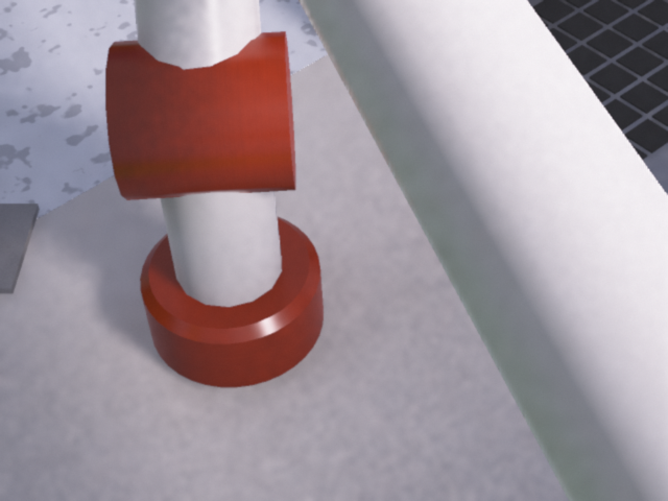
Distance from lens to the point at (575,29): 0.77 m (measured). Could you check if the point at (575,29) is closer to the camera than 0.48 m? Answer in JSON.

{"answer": false}

